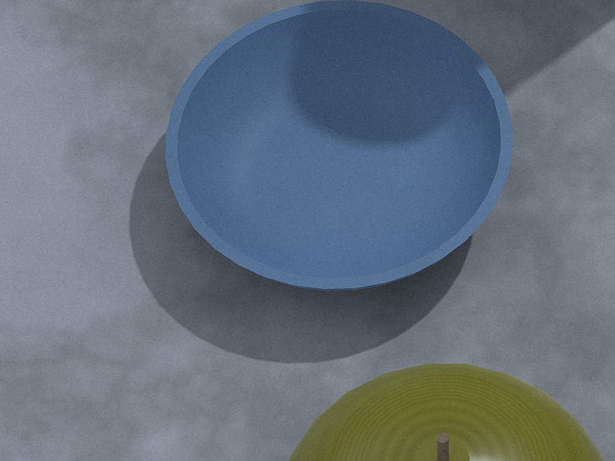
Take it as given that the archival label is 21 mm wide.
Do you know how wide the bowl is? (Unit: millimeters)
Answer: 86
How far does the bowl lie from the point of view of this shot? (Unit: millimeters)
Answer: 835
